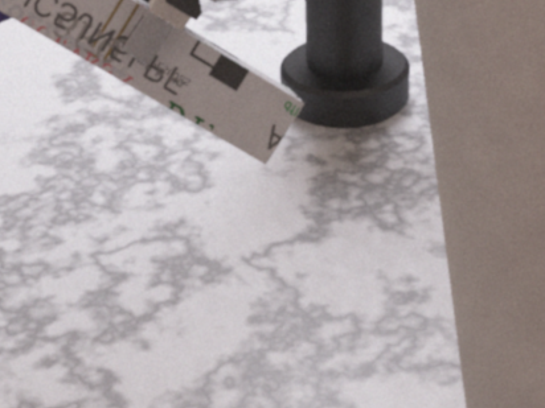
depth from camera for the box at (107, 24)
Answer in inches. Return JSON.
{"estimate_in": 31.6}
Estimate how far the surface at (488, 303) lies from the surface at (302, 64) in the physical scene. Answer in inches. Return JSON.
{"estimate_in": 34.8}
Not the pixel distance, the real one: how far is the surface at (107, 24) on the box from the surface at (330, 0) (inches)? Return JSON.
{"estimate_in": 16}
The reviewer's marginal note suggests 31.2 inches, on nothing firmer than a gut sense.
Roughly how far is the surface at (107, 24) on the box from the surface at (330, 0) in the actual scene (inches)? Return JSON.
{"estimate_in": 16}
